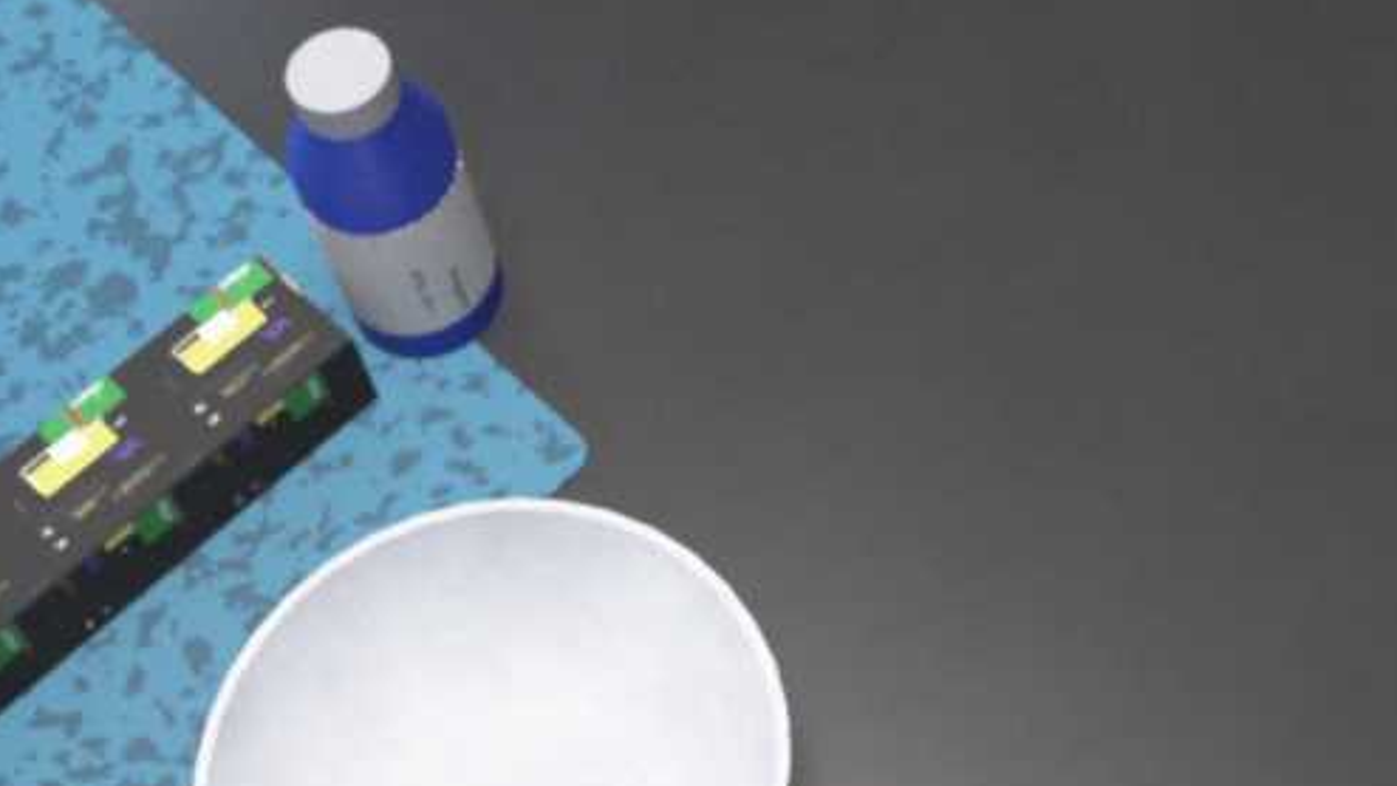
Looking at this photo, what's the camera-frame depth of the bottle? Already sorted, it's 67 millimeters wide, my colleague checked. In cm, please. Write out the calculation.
Physical span: about 6.7 cm, as given
Opposite edges: (311, 226), (461, 161)
Span in pixels = sqrt((461 - 311)^2 + (226 - 161)^2) = 163 px
Focal length: about 2510 px
Depth = focal length * physical span / span in pixels = 2510 * 6.7 / 163 = 103.2 cm
